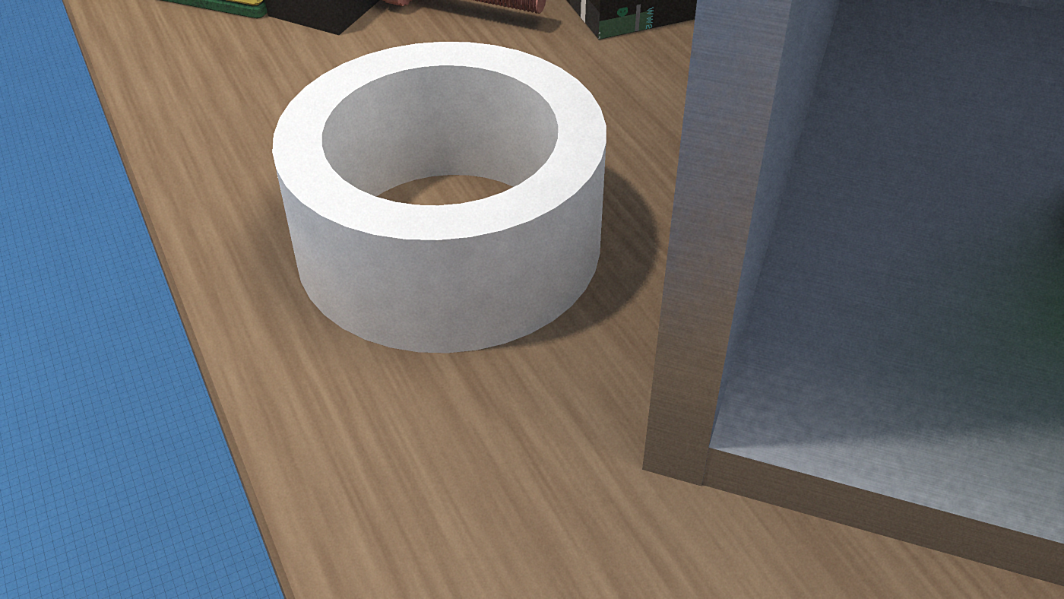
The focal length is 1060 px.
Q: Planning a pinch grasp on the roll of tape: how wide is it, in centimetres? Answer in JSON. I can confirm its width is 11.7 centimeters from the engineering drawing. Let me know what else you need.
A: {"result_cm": 11.7}
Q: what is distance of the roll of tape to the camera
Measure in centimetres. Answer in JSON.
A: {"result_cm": 36.1}
